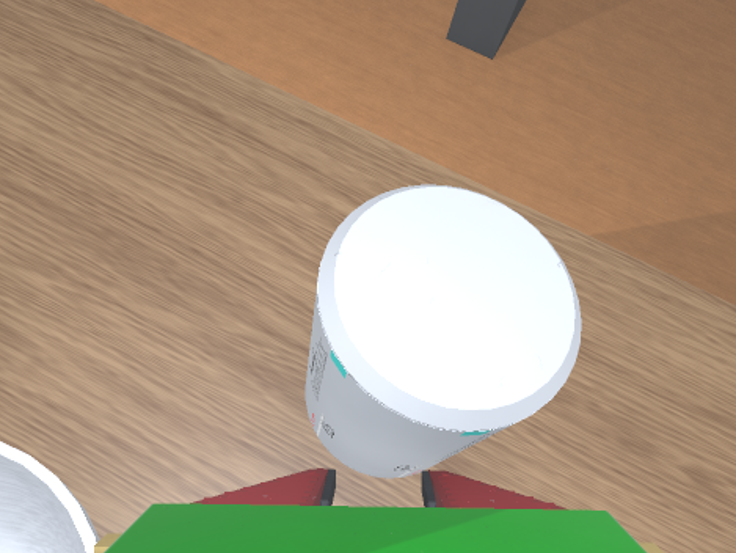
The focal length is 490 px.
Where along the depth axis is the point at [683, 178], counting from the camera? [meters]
1.59 metres.

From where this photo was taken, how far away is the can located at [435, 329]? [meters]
0.124 metres.

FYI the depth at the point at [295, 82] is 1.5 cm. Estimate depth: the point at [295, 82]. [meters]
It looks closer to 1.54 metres, so I'd double-check that 1.5 cm.

